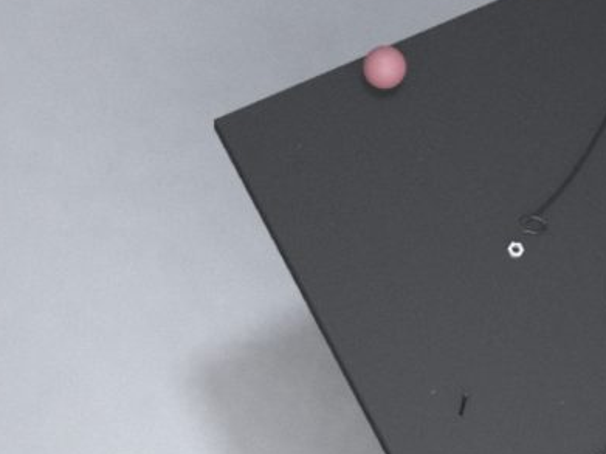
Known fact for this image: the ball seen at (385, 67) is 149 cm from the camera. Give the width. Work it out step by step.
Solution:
Depth = 149.0 cm (given)
Opposite edges: (363, 66), (405, 66)
Apparent size = 405 − 363 = 42 px
Focal length ≈ 1330 px
Actual size = depth × apparent size / focal length = 149.0 × 42 / 1330 = 4.7 cm
